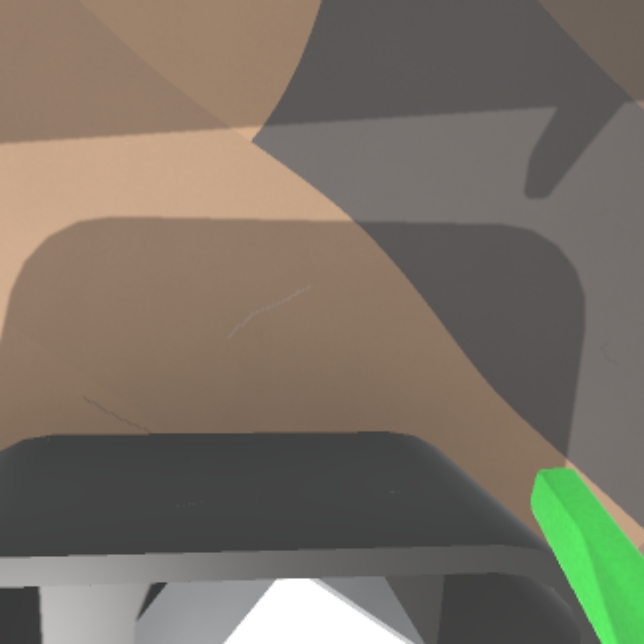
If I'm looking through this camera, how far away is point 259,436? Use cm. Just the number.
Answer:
15.5
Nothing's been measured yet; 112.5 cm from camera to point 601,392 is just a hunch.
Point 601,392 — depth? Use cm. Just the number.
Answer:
17.3
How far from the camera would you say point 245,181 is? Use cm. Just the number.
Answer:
14.9
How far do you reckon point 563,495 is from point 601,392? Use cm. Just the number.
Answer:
7.9
